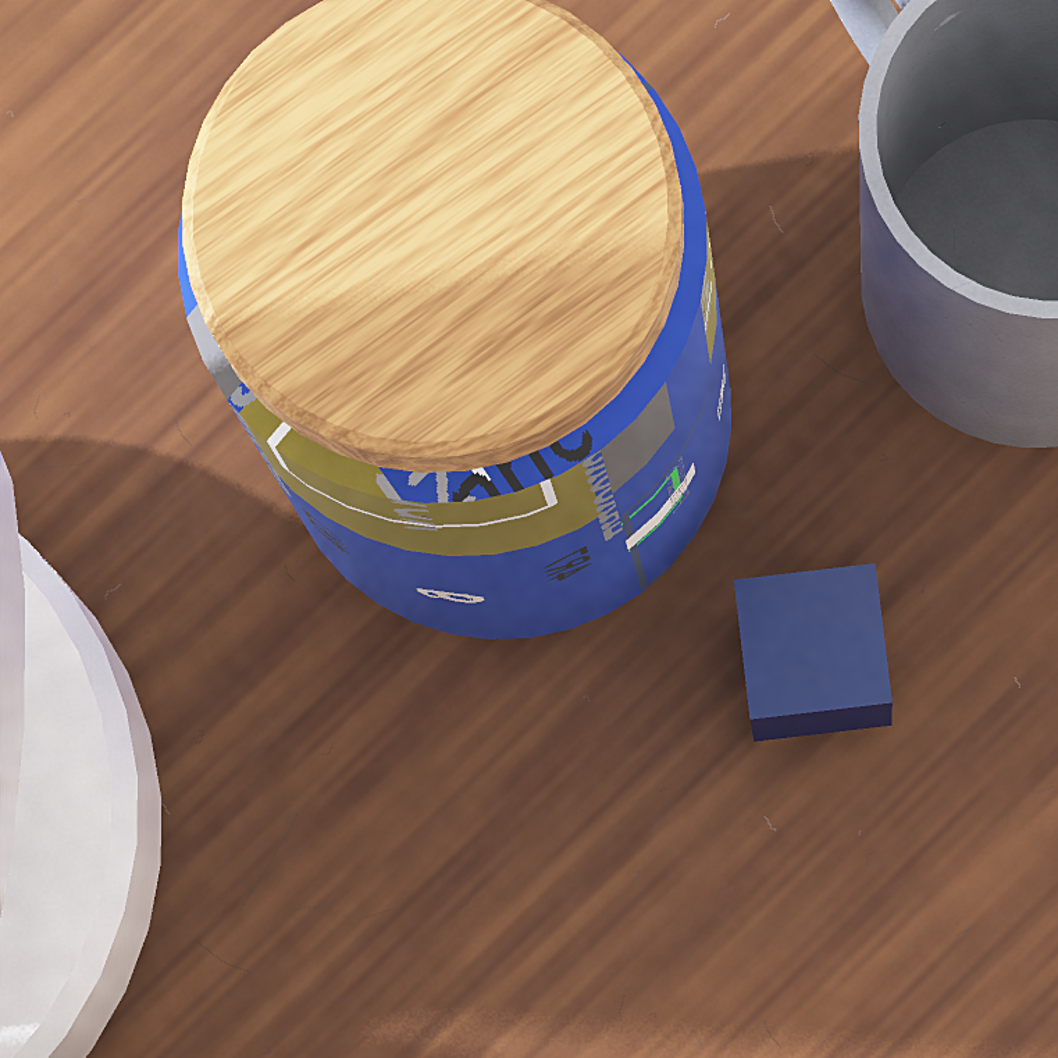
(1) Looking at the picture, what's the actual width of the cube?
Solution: 0.026 m
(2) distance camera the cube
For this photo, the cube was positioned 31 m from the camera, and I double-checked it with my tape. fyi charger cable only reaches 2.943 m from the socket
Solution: It looks closer to 0.808 m, so I'd double-check that 31 m.
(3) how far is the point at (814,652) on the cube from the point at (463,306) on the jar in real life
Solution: 0.137 m
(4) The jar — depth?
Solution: 0.694 m
